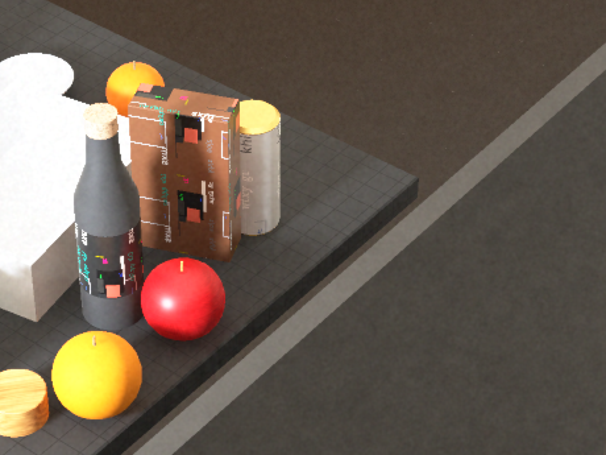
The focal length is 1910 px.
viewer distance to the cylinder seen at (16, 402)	1.7 m
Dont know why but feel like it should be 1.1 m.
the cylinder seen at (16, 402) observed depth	1.7 m
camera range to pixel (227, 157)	1.8 m
